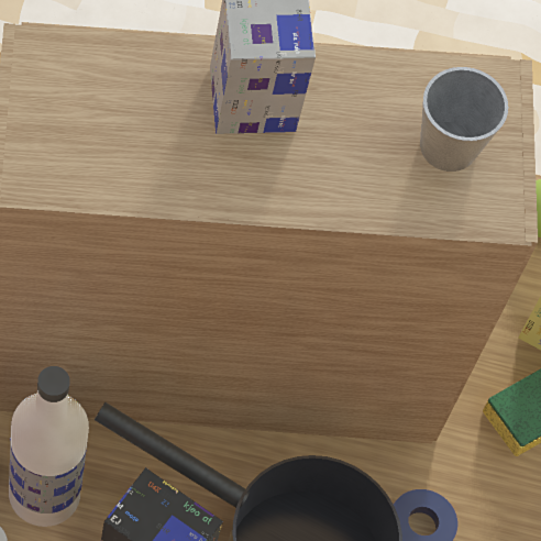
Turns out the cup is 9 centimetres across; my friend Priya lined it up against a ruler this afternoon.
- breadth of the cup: 9 centimetres.
